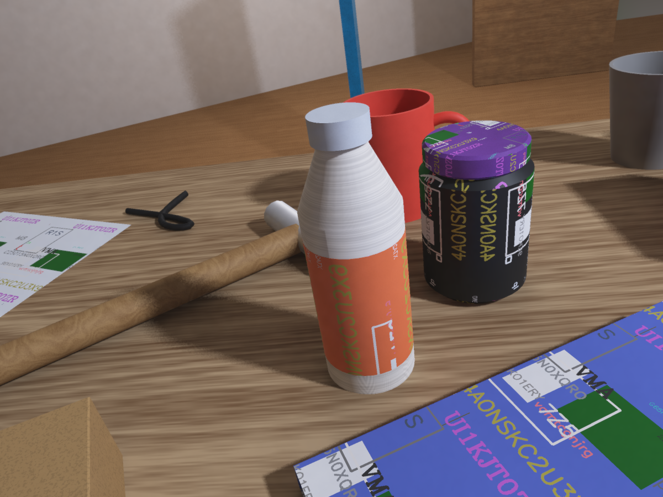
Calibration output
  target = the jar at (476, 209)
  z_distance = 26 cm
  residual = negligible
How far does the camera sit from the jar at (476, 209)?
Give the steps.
Distance = 26.0 cm (as stated)
There's nothing to calculate: the depth is 26.0 cm.
